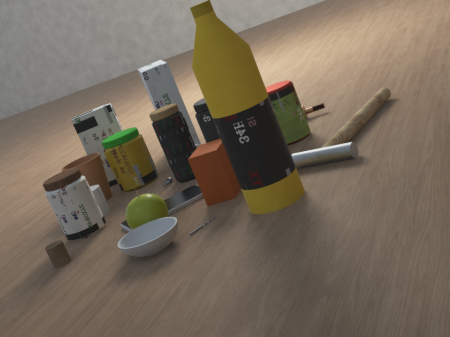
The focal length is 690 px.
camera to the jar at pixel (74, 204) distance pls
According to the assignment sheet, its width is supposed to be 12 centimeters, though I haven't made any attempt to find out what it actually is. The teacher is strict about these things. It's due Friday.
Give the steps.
True span ≈ 7.6 cm
Endpoints: (55, 214), (94, 195)
Apparent span = √((94 − 55)² + (214 − 195)²) = 43 px
Depth = focal length × true span / apparent span = 690 × 7.6 / 43 = 122.0 cm
